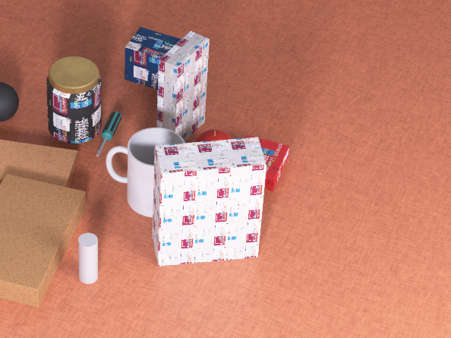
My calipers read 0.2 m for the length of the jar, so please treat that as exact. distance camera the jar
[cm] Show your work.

Actual size ≈ 20.0 cm (from the question)
Opposite edges: (73, 56), (73, 143)
Apparent size = 143 − 56 = 87 px
Focal length ≈ 1580 px
Distance from the camera = focal length × actual size ÷ apparent size = 1580 × 20.0 ÷ 87 = 363.2 cm
